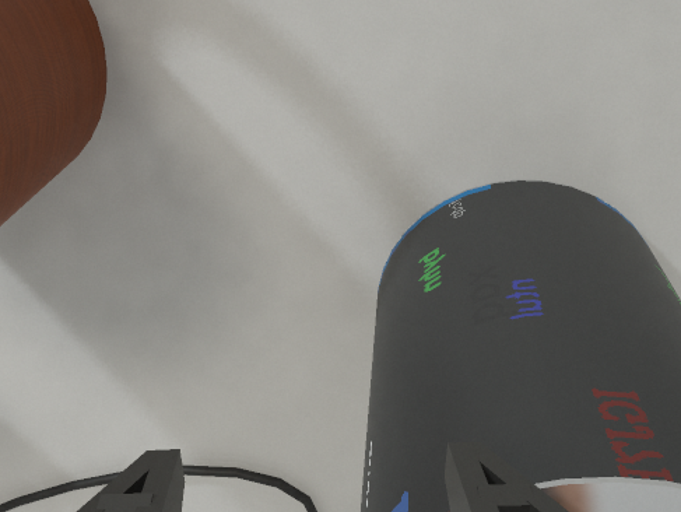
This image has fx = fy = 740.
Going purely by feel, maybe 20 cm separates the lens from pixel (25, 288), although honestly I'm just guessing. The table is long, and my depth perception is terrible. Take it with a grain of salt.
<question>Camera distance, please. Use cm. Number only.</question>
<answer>22</answer>
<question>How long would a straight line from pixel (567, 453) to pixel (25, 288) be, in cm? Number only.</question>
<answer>17</answer>
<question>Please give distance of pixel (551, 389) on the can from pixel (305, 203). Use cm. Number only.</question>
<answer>10</answer>
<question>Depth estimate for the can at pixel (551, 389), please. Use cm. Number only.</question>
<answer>12</answer>
